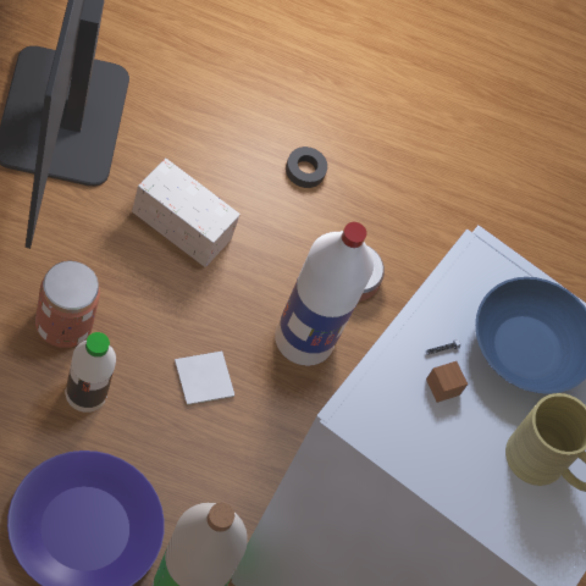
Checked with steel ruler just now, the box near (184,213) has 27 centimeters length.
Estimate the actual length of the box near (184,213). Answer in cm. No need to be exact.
27 centimeters.

